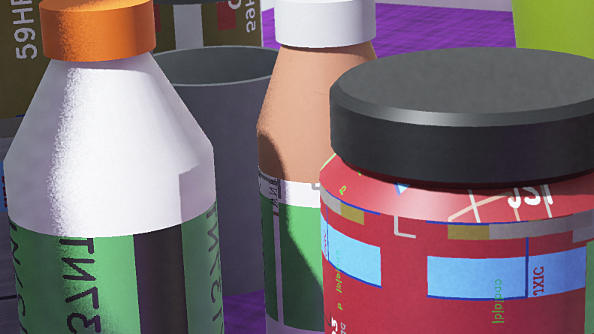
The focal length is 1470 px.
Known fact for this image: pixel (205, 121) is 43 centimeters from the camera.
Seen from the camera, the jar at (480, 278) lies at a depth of 23 centimeters.
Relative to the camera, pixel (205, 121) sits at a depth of 43 centimeters.
